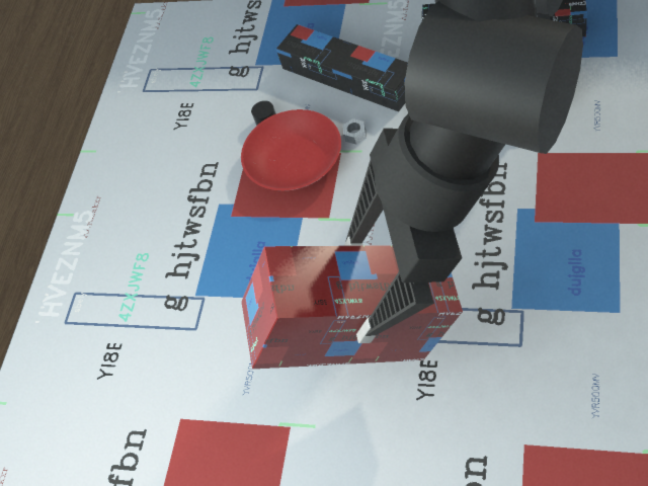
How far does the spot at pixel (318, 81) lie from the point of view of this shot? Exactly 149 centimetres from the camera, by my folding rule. 149 centimetres
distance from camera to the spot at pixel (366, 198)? 98.1 centimetres
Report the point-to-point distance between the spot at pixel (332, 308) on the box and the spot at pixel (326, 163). 45.6 centimetres
